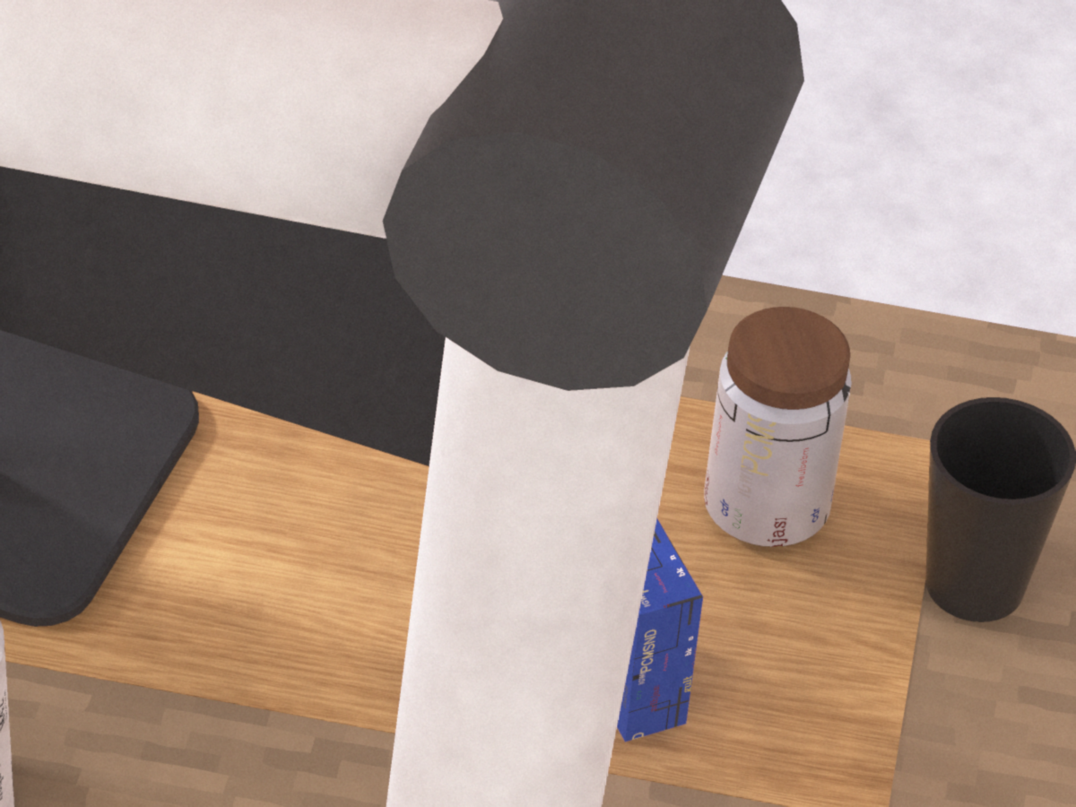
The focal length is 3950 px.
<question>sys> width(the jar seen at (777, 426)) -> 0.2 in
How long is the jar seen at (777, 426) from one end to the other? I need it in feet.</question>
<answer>0.4 feet</answer>
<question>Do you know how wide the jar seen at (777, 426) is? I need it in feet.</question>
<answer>Roughly 0.2 feet. The 0.2 in figure must have the wrong number or unit.</answer>
